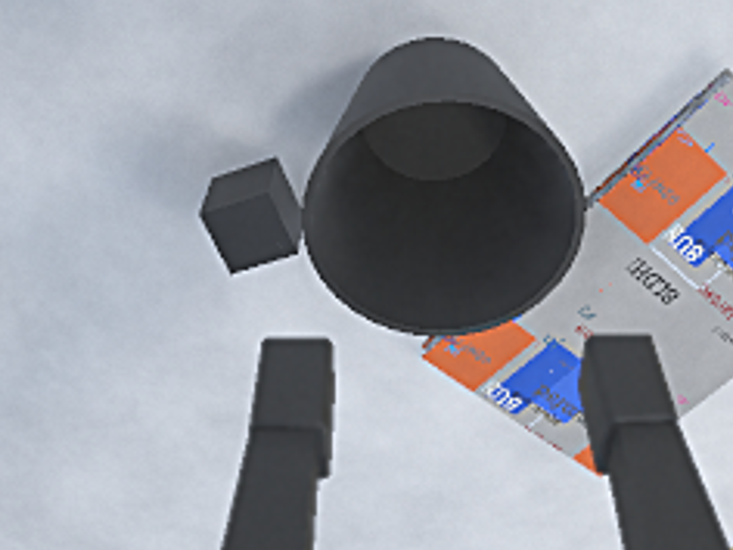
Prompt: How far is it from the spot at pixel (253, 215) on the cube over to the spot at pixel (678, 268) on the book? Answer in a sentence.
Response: The 3D distance between the spot at pixel (253, 215) on the cube and the spot at pixel (678, 268) on the book comes to 7.1 in.

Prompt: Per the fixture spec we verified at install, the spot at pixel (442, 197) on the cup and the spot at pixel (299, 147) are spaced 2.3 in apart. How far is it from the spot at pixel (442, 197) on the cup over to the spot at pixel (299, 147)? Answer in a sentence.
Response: As the crow flies, the spot at pixel (442, 197) on the cup to the spot at pixel (299, 147) is 2.3 in.

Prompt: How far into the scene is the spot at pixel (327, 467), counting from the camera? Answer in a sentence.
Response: The range from the camera to the spot at pixel (327, 467) is 4.6 in.

